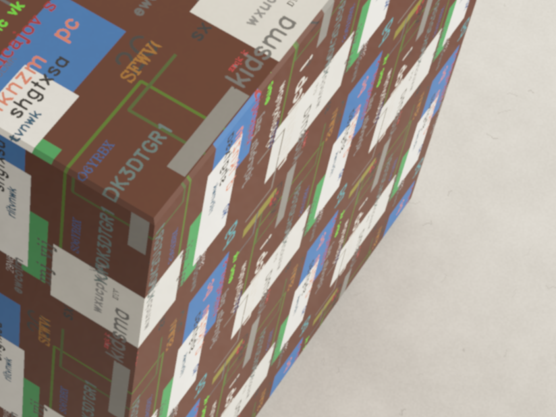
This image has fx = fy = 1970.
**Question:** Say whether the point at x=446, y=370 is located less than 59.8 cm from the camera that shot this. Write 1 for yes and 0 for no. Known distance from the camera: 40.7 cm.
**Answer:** 1

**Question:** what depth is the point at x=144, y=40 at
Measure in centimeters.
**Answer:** 26.2 cm

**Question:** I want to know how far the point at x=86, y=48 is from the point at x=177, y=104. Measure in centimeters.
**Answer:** 1.5 cm

